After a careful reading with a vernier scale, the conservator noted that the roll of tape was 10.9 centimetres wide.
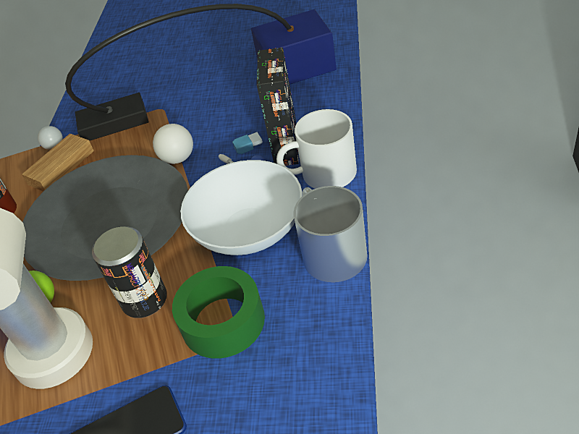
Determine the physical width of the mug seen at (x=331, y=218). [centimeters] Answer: 8.7 centimetres.
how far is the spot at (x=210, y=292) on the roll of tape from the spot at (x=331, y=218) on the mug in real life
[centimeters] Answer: 20 centimetres.
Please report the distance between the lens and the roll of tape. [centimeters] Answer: 89.9 centimetres.
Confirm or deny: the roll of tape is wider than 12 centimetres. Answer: No.
